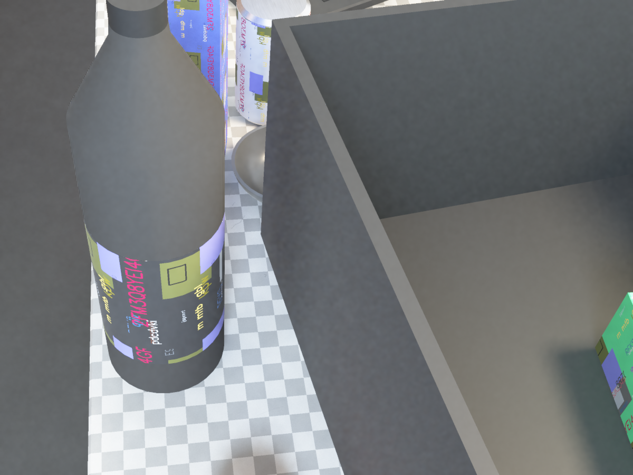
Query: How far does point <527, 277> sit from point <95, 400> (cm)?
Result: Around 36.6 centimeters
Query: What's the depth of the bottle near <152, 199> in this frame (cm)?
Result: Around 47.1 centimeters
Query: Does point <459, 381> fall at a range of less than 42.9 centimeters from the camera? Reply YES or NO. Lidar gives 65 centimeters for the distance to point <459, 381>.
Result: NO
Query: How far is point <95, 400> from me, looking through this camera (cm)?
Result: Around 61.7 centimeters
